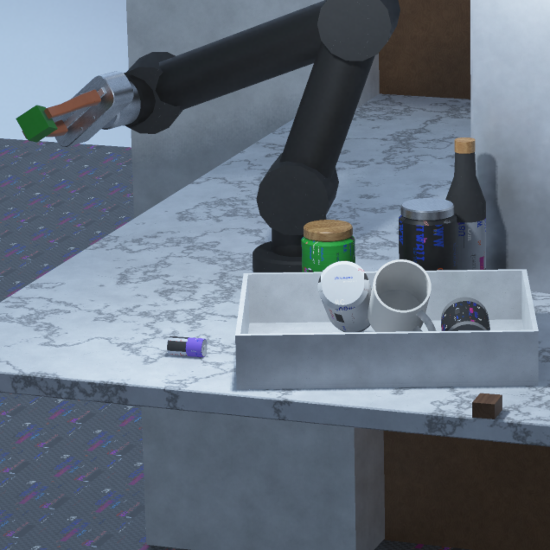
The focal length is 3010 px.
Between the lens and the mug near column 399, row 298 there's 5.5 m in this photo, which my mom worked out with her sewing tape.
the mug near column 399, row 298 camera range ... 5.5 m
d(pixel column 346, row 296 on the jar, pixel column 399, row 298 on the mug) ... 0.12 m
